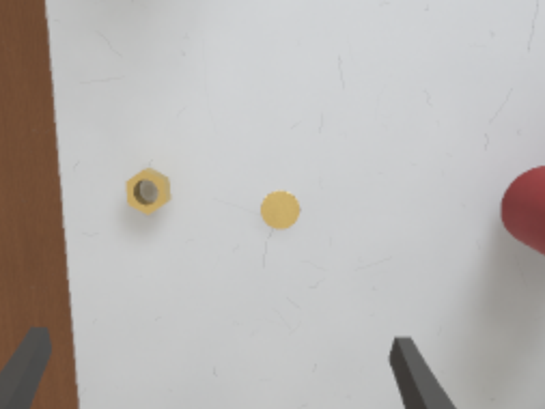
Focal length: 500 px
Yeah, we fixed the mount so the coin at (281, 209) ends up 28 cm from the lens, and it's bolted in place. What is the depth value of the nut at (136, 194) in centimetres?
27.7 cm.
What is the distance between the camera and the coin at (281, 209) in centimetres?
28 cm from the camera.
